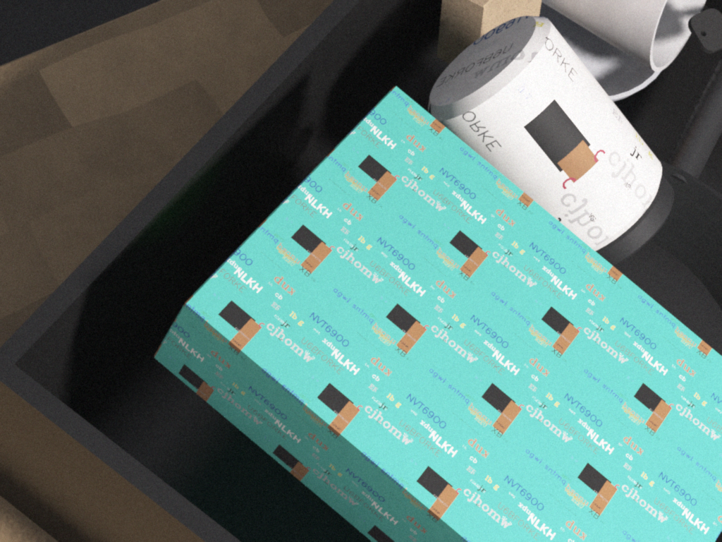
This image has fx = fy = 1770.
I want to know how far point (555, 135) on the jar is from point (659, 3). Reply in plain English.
In the real scene, point (555, 135) on the jar and point (659, 3) are separated by 17.3 centimetres, point to point.

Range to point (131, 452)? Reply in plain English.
The z-distance from the camera to point (131, 452) is 103.4 centimetres.

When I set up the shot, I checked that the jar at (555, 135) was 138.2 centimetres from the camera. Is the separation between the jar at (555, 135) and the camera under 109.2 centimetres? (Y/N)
N

